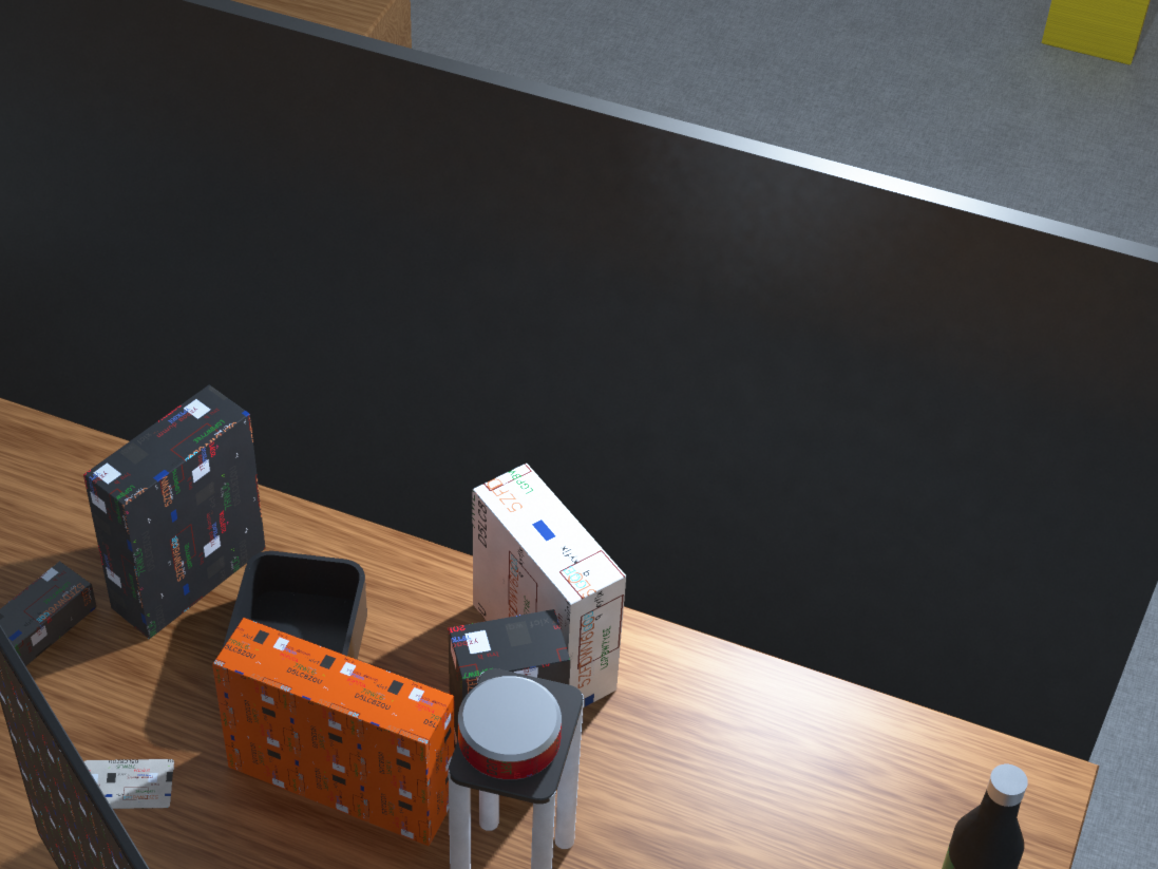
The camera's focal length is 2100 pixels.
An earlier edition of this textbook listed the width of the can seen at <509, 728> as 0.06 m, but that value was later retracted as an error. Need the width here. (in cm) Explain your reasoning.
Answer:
Distance from the camera ≈ 171.2 cm
Edges: (458, 728), (561, 728)
Size in pixels = 561 - 458 = 103 px
Physical size = distance from the camera * size in pixels / focal length = 171.2 * 103 / 2100 = 8.4 cm
